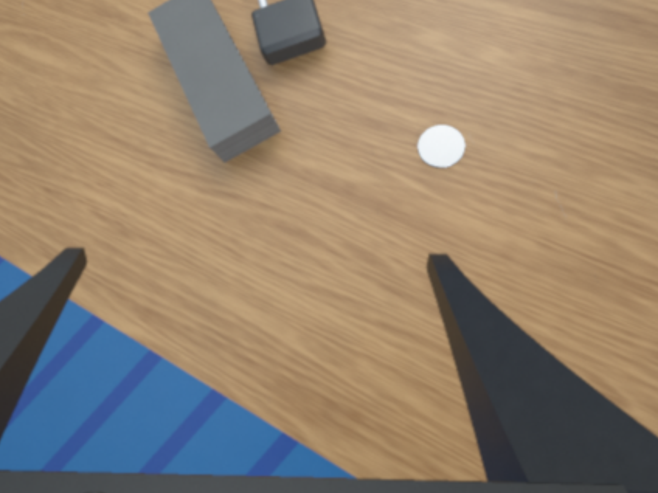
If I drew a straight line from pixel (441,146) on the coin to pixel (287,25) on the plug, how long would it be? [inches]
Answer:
About 3.8 inches.
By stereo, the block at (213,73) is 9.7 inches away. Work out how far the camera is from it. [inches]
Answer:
9.7 inches.
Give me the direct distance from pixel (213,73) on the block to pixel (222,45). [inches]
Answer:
About 0.6 inches.
